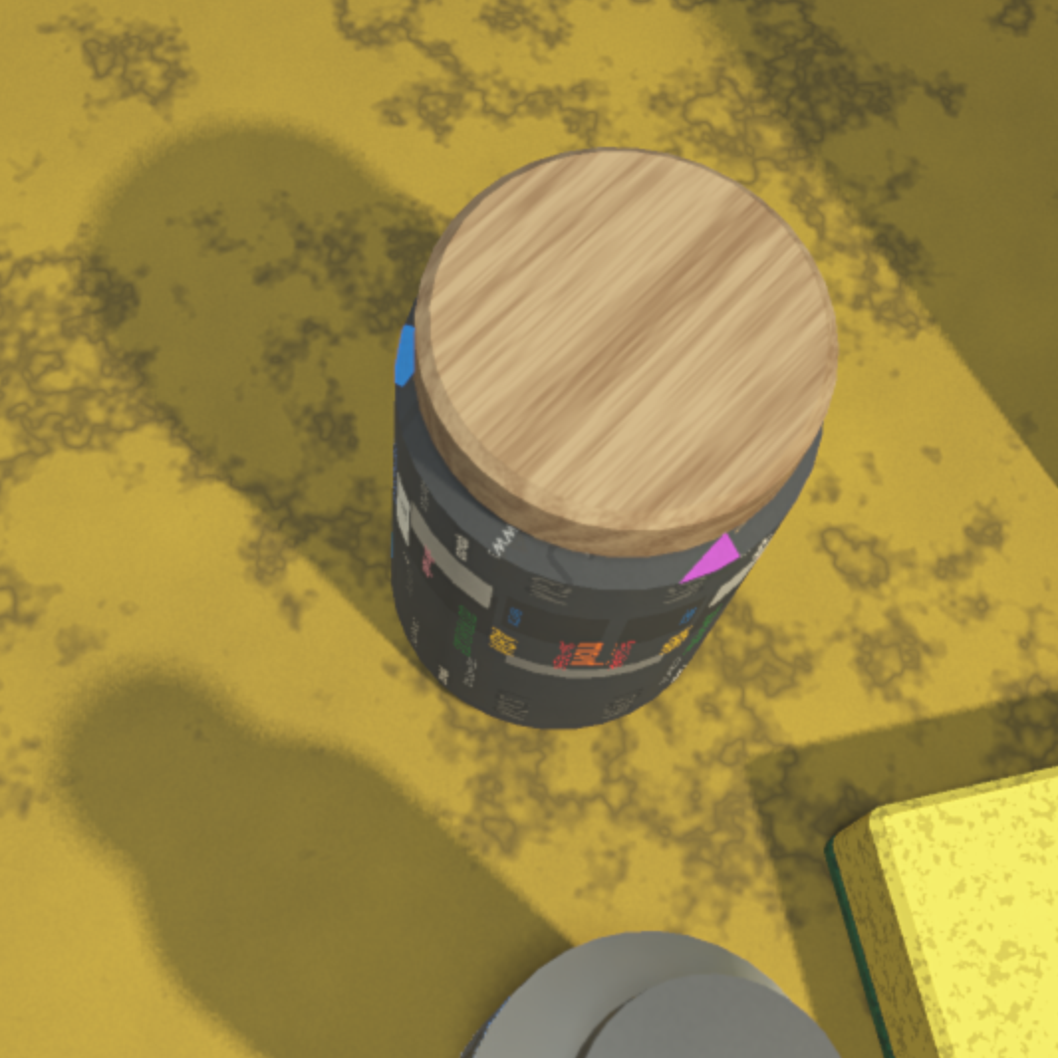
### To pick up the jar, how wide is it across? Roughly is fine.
Roughly 6 cm

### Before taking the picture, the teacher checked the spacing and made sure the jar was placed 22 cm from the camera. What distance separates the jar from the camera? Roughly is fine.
22 cm

